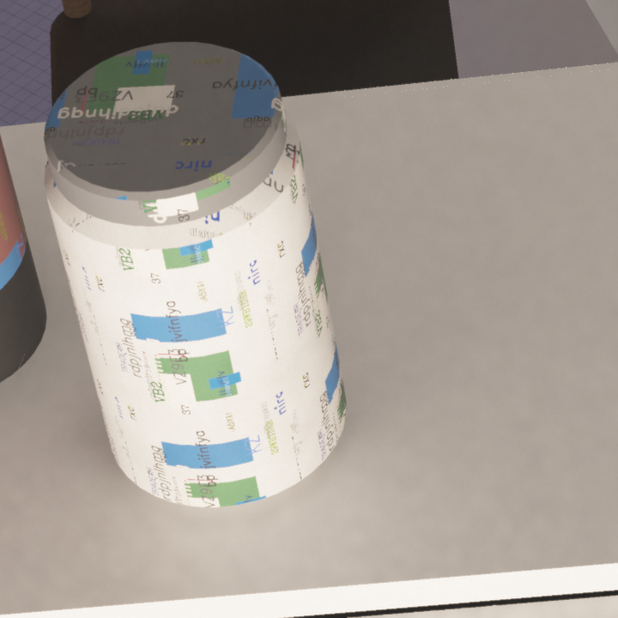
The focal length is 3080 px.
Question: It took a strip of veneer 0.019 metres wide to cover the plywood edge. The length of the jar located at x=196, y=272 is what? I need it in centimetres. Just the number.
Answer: 16.4

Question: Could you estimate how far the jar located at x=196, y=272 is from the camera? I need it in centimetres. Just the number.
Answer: 99.6

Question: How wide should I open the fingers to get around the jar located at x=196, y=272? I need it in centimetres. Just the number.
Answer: 8.4

